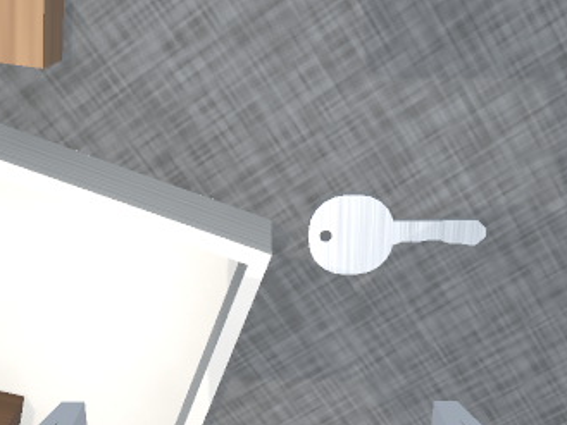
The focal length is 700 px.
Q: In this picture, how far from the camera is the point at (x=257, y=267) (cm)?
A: 20.3
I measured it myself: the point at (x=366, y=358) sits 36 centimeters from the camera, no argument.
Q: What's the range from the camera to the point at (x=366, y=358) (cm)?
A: 36
